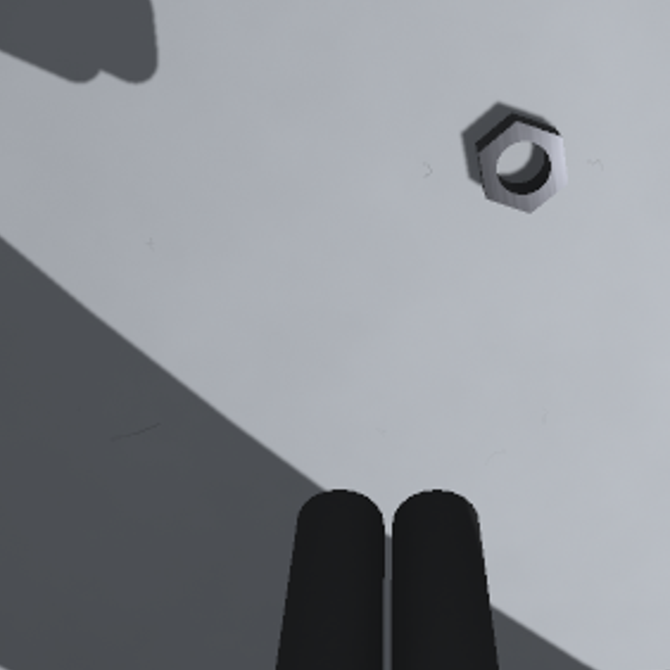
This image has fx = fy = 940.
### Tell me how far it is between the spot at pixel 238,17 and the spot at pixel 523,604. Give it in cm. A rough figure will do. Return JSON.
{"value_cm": 24}

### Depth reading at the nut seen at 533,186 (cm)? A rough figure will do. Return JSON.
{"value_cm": 29}

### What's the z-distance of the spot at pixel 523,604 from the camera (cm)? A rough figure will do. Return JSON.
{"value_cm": 37}

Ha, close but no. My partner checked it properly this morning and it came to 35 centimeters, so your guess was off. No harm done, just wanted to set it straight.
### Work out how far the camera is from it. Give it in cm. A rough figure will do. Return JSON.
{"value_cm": 35}

